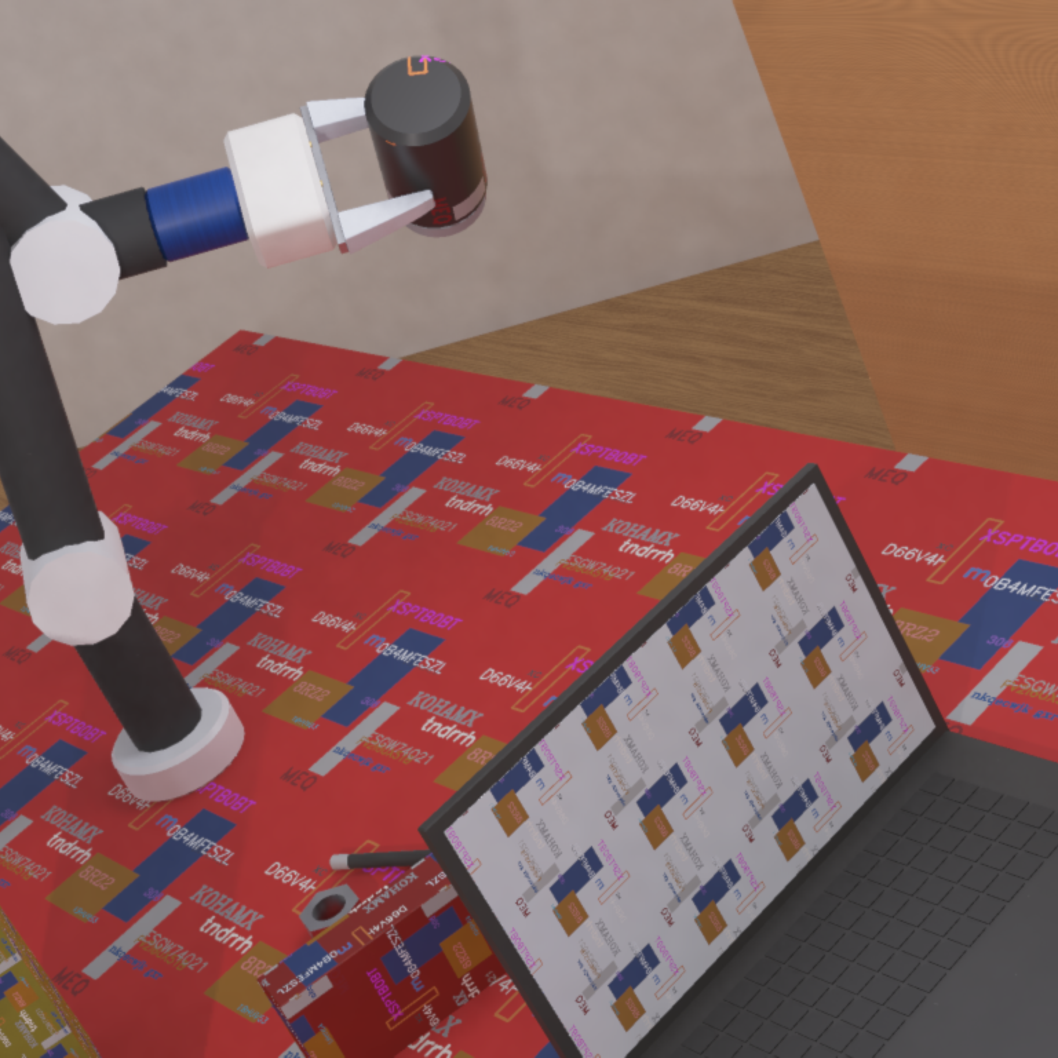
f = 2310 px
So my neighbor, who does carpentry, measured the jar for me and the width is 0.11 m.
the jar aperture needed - 0.11 m
